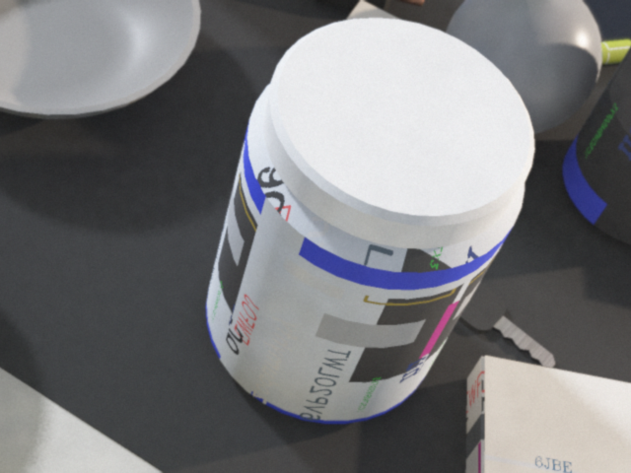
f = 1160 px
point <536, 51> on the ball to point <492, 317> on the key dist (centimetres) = 10.7
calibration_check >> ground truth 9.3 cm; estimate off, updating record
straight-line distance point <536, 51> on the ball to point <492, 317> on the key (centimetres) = 9.3
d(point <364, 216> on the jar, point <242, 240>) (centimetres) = 5
